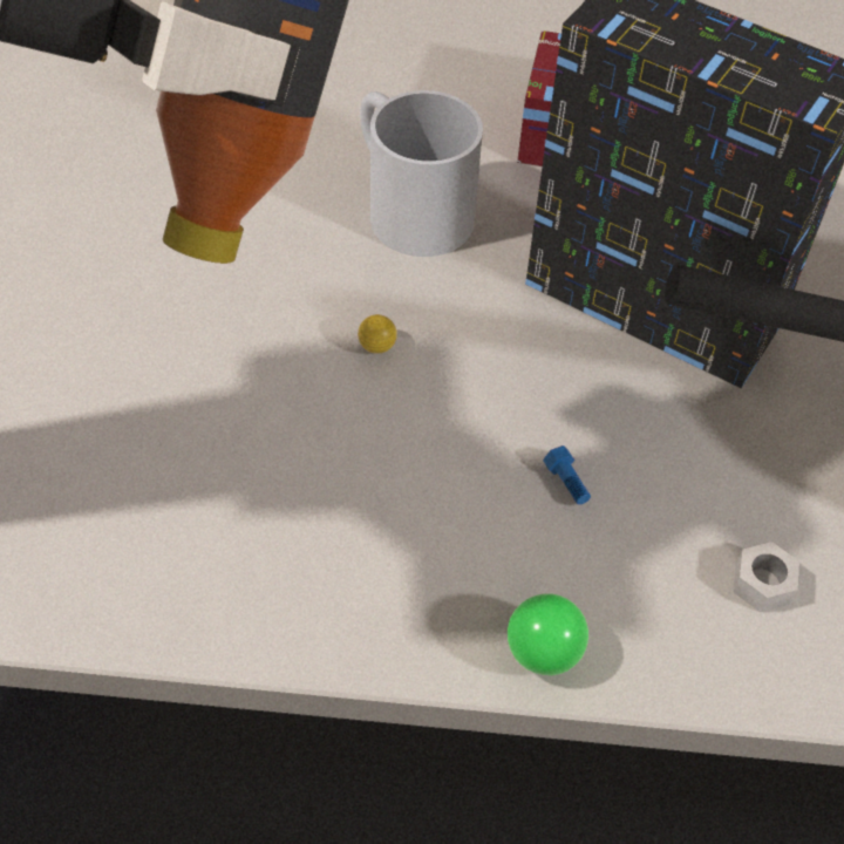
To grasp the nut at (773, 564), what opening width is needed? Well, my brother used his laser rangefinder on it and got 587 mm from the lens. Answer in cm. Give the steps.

Depth = 58.7 cm, as given
Edge pixels: (738, 557), (793, 596)
Span in the image = sqrt((793 - 738)^2 + (596 - 557)^2) = 67 px
Focal length ≈ 1260 px
Actual span = depth * span in the image / focal length = 58.7 * 67 / 1260 = 3.1 cm
